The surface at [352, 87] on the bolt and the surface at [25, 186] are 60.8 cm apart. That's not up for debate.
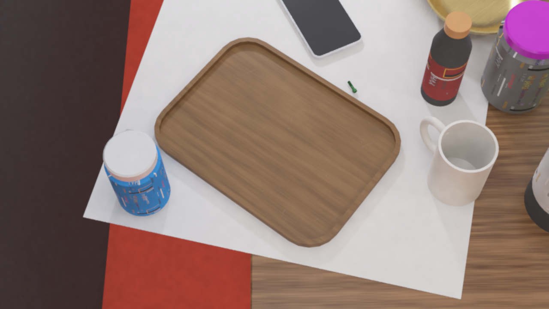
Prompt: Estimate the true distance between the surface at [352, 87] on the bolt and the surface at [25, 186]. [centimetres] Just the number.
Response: 60.8

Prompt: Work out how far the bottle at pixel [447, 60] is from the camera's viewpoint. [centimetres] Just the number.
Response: 112.6

